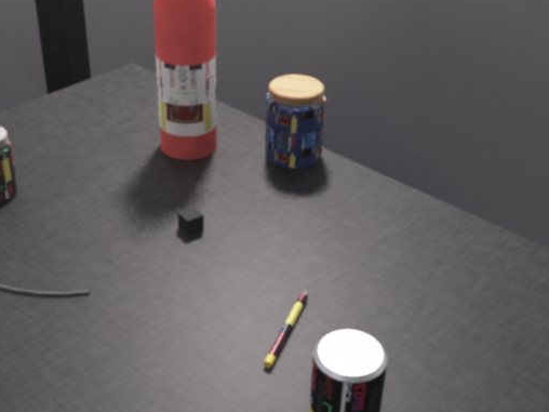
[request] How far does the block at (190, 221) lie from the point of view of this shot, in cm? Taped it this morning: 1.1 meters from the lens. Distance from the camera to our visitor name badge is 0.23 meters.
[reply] 110 centimetres
